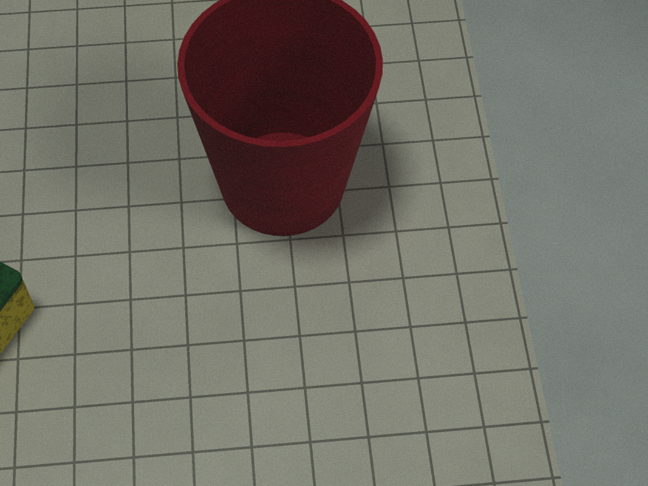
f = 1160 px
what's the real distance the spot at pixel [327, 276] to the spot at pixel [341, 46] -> 4.3 in.
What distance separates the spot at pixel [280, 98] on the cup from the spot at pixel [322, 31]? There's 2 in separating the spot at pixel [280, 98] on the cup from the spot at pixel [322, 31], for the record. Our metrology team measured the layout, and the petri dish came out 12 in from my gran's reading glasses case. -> 2 in.
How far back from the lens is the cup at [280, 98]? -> 22.1 in.
